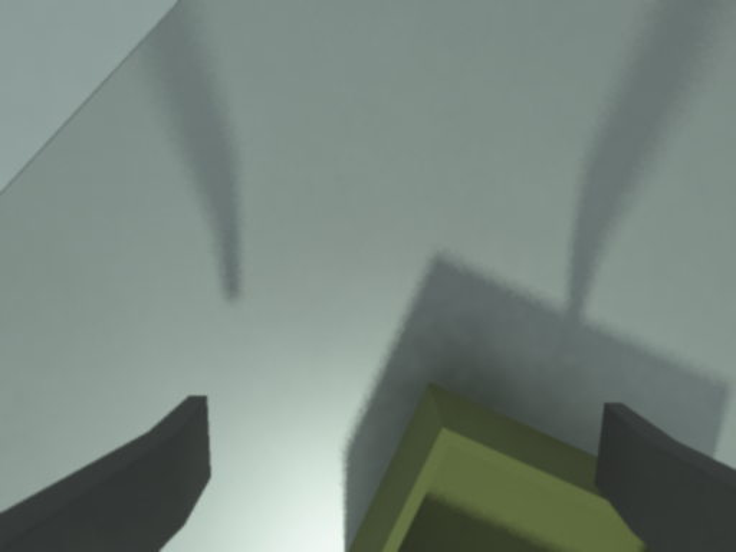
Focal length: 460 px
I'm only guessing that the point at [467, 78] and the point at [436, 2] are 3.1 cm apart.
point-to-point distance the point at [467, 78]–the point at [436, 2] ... 2.3 cm
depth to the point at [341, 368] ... 14.6 cm
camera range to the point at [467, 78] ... 13.5 cm
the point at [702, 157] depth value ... 13.6 cm
